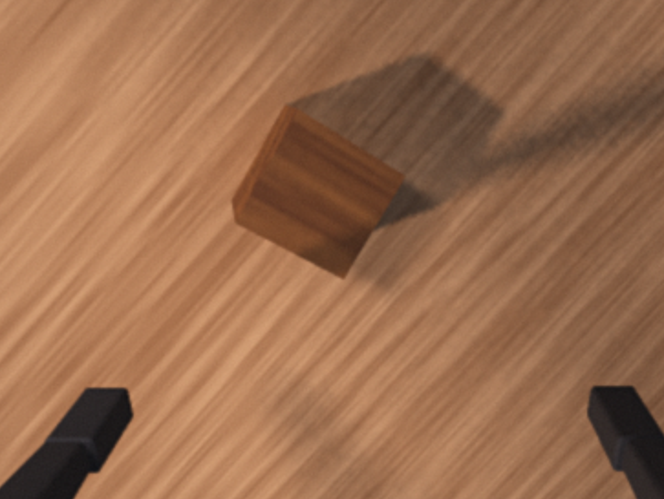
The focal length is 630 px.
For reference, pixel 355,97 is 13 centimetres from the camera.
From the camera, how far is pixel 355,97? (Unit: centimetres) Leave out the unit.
13
